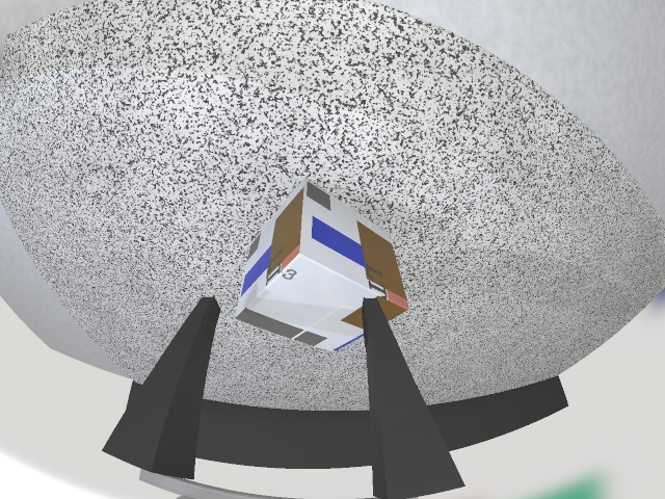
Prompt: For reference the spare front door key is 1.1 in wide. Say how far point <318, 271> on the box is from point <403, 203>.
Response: 3.4 in

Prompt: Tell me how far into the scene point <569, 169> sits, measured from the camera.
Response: 5.9 in

